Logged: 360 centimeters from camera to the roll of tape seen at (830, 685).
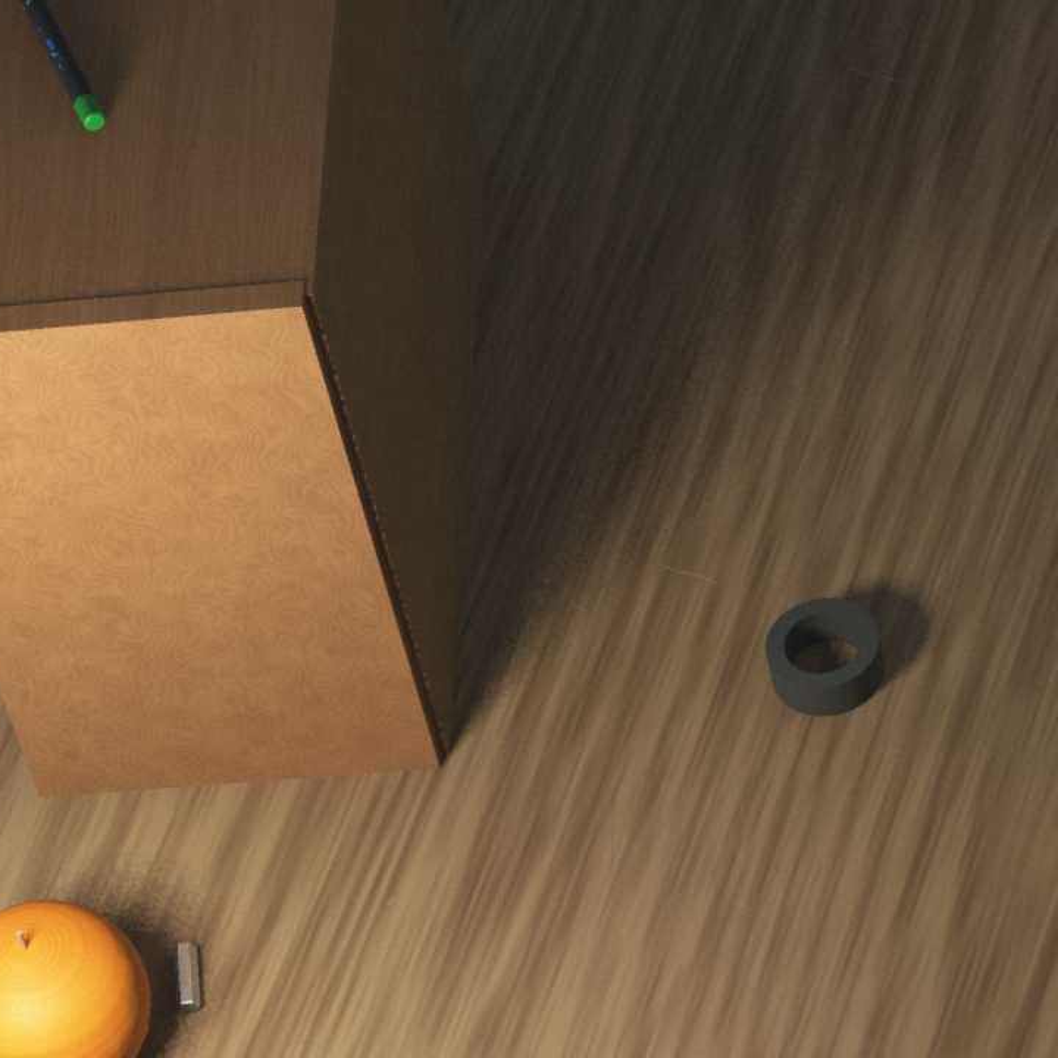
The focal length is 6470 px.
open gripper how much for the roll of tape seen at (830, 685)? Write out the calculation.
Distance from the camera ≈ 360.0 cm (given)
Endpoints: (770, 669), (881, 644)
Span in the image = √((881 - 770)² + (669 - 644)²) = 114 px
Physical span = distance from the camera × span in the image / focal length = 360.0 × 114 / 6470 = 6.3 cm
